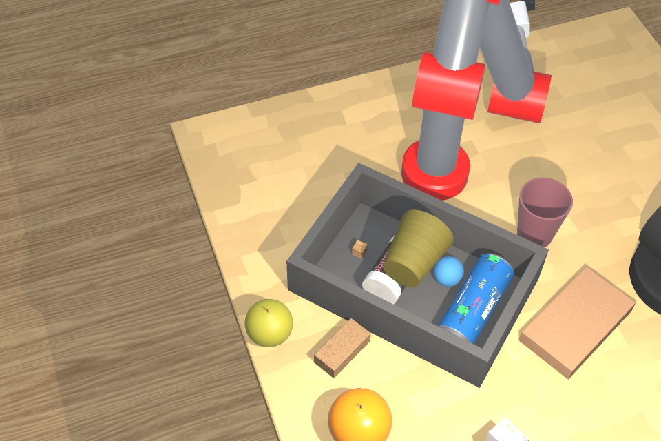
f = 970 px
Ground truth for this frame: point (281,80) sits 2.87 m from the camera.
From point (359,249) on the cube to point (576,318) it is 0.32 m.
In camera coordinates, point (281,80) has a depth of 2.87 m.
